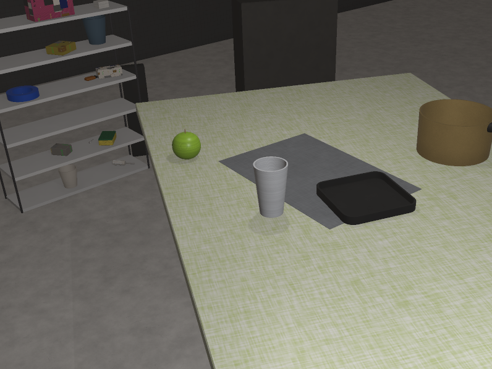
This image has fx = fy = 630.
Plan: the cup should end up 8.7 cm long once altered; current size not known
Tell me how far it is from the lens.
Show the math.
Physical size ~ 11.6 cm
Edge pixels: (270, 156), (270, 217)
Apparent size = 217 - 156 = 61 px
Depth = focal length * physical size / apparent size = 630 * 11.6 / 61 = 119.8 cm
